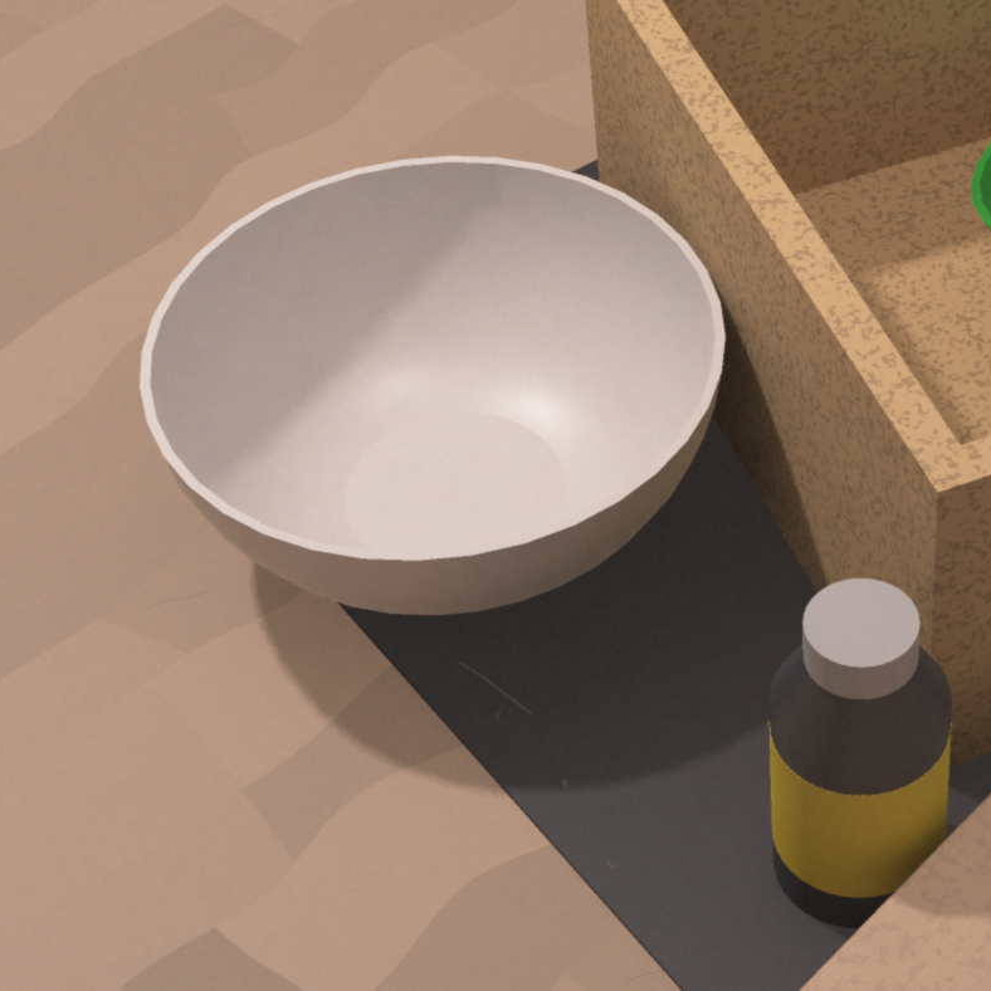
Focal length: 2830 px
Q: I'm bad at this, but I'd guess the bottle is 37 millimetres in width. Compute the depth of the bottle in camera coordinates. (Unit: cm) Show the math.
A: Real span ≈ 4.7 cm
Edge pixels: (770, 753), (948, 753)
Span in the image = 948 - 770 = 178 px
Depth = focal length * real span / span in the image = 2830 * 4.7 / 178 = 74.7 cm
